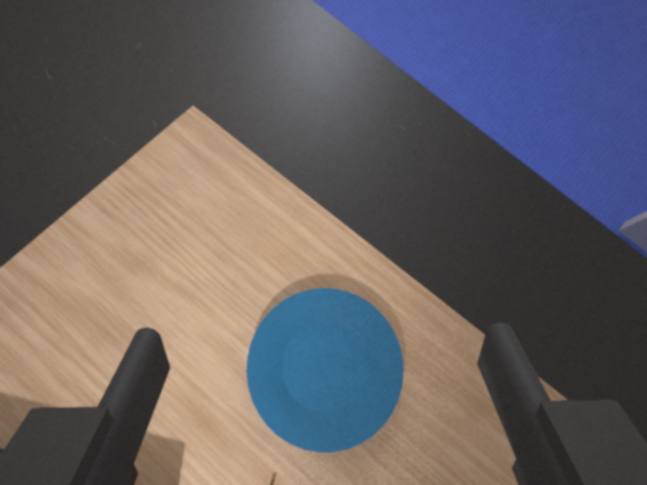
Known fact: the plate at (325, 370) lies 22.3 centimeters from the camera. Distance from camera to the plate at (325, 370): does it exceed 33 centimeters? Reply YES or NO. NO
